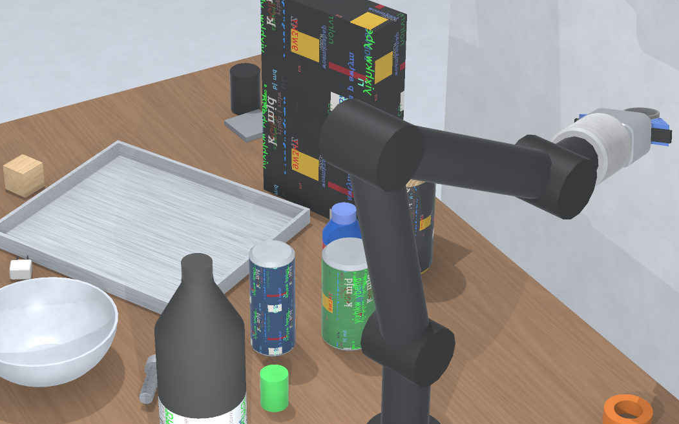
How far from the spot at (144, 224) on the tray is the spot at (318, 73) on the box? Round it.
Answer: 0.3 metres
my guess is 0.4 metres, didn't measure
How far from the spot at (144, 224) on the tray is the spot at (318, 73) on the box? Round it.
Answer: 0.3 metres
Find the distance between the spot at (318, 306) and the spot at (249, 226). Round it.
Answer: 0.2 metres
